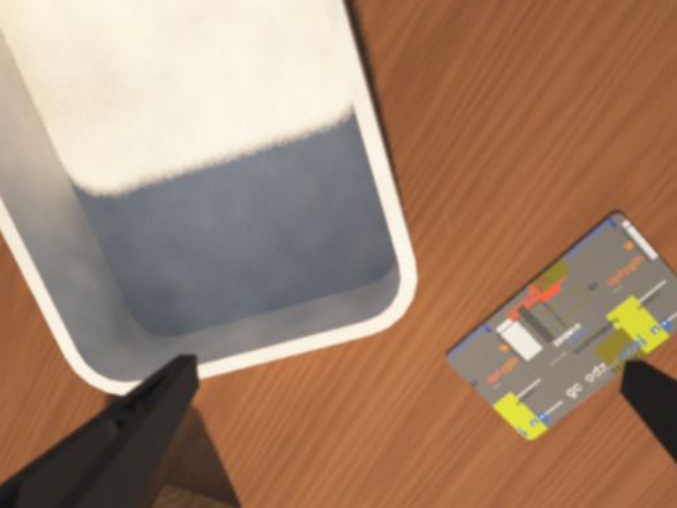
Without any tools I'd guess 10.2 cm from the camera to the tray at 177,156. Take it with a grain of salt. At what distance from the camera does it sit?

About 19.6 cm

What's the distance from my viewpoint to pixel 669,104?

About 17.9 cm

